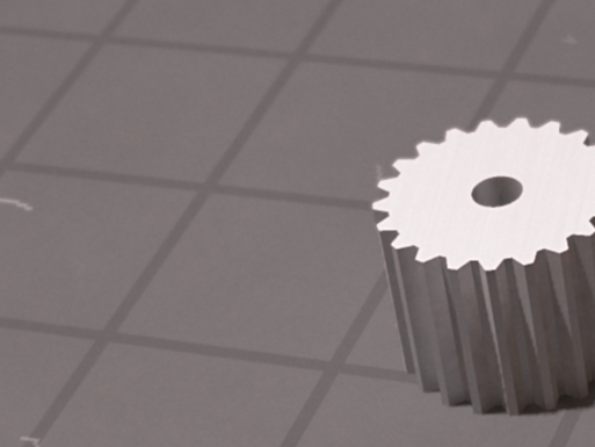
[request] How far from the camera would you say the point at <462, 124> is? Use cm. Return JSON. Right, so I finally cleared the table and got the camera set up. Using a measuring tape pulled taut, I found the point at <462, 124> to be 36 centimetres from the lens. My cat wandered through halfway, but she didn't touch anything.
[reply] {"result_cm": 36}
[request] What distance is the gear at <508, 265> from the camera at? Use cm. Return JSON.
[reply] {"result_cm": 30}
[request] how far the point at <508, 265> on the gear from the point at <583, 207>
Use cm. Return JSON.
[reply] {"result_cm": 1.2}
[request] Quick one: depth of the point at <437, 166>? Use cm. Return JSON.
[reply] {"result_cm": 31.6}
